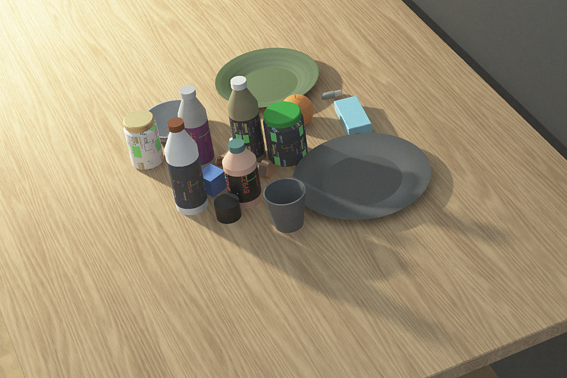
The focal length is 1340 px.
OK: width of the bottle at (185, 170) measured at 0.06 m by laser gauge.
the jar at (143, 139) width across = 0.06 m.
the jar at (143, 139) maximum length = 0.12 m.
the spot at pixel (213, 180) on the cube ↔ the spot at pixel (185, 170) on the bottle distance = 0.1 m.
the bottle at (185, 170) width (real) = 0.06 m.
